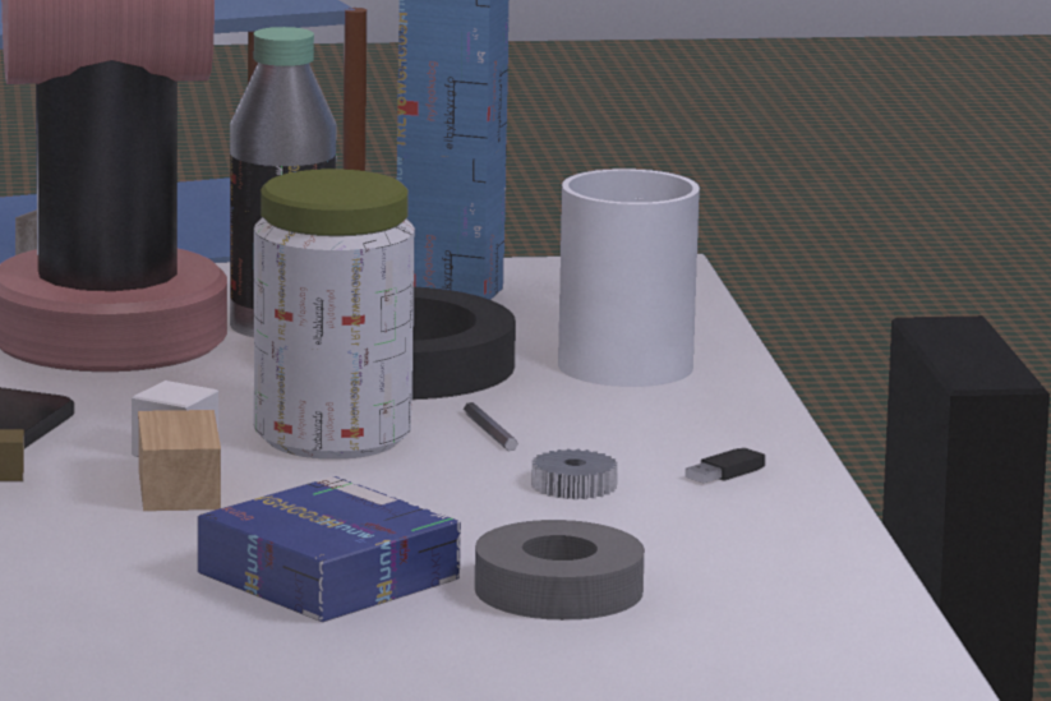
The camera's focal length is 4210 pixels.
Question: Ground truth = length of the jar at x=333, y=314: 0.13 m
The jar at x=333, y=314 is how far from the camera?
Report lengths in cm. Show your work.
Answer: Physical size: about 13.0 cm, as given
Opposite edges: (333, 170), (333, 459)
Apparent size = 459 - 170 = 289 px
Distance from the camera = focal length * physical size / apparent size = 4210 * 13.0 / 289 = 189.4 cm
